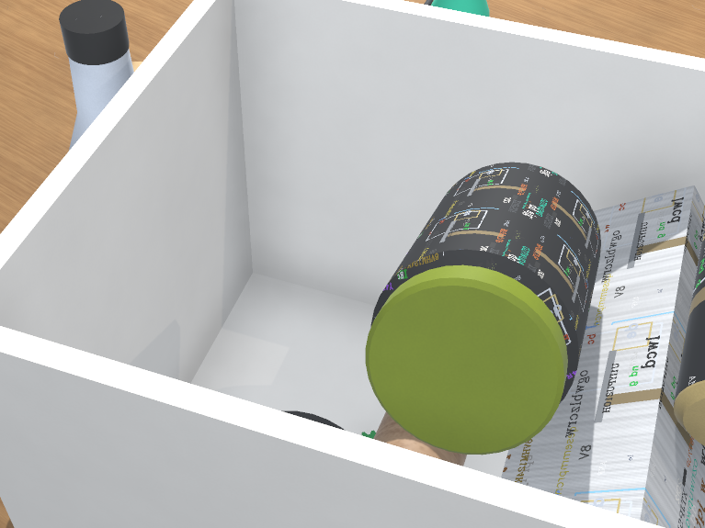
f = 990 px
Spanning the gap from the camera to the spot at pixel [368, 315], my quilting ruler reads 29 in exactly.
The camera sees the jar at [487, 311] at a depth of 15 in.
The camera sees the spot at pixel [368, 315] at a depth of 29 in.
